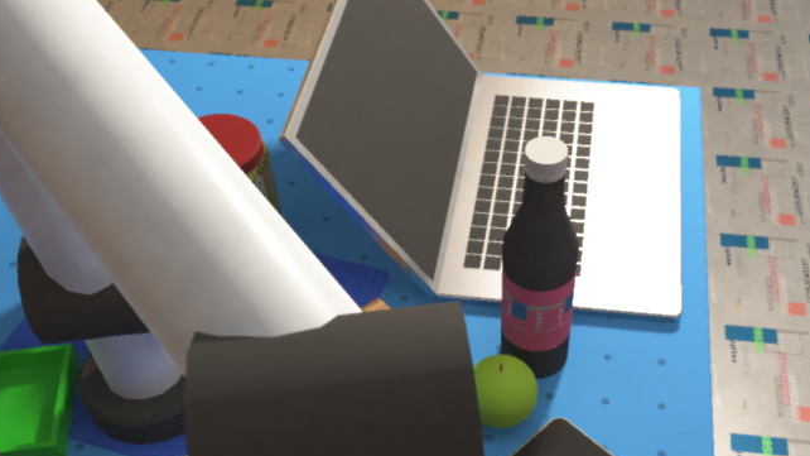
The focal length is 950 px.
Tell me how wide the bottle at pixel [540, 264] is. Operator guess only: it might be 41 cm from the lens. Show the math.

Distance ≈ 72.8 cm
Edges: (502, 256), (576, 258)
Apparent size = √((576 - 502)² + (258 - 256)²) = 74 px
Real size = distance · apparent size / focal length = 72.8 · 74 / 950 = 5.7 cm
